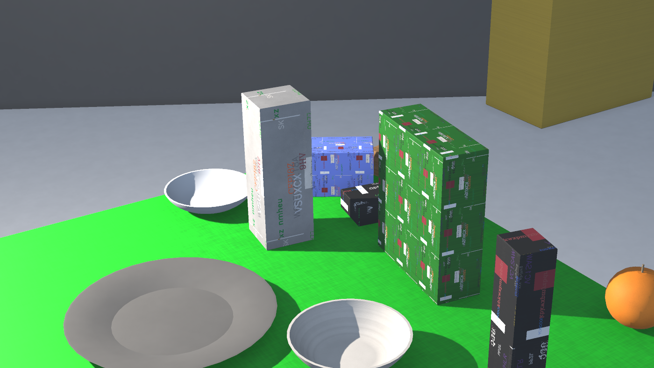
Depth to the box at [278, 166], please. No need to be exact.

1.2 m, roughly.

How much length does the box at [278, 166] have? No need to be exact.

I'd say 0.2 m.

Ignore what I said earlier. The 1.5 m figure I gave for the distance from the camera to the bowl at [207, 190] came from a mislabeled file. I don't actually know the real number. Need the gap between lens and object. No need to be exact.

Its depth is about 1.4 m.

